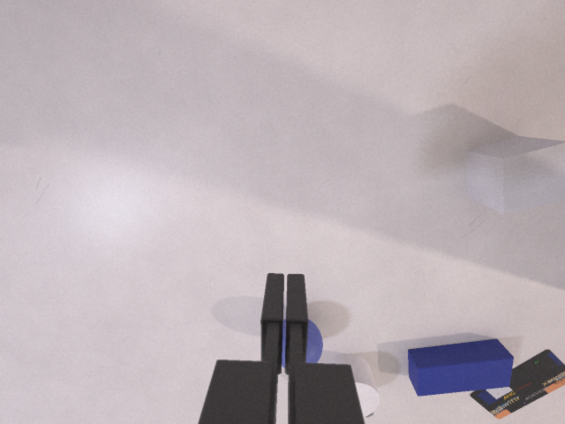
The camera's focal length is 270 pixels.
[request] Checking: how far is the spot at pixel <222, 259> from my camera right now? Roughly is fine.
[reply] 0.22 m
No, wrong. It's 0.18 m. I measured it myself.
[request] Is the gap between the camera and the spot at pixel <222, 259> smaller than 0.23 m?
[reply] Yes
